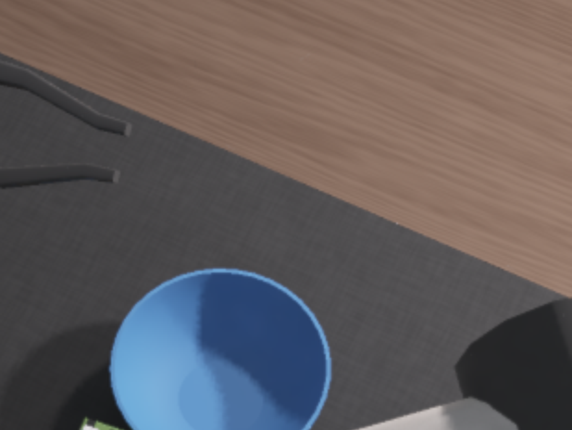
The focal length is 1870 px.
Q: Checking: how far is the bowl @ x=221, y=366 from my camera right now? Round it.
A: around 58 inches
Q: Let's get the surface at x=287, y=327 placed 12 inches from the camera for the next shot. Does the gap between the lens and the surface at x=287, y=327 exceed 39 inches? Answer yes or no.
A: yes
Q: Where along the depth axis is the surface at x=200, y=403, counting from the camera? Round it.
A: around 57 inches
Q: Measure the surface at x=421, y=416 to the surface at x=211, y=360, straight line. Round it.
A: around 22 inches
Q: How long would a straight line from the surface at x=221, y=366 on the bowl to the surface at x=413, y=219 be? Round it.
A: around 34 inches
